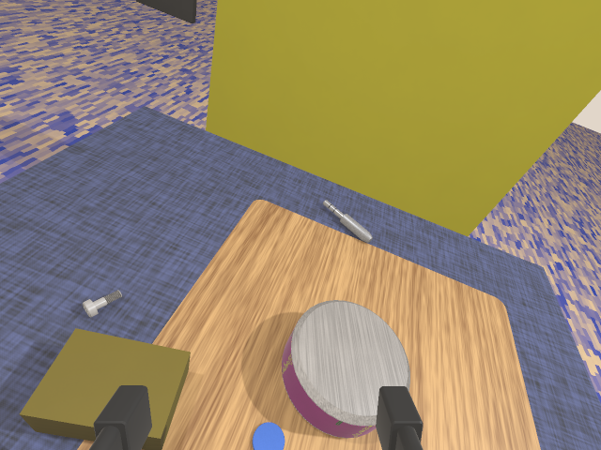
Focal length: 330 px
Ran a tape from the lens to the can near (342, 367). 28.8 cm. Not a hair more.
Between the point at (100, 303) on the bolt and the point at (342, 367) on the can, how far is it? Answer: 23.1 cm
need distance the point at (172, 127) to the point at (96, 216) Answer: 24 cm
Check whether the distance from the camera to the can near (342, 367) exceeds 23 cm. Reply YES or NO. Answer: YES
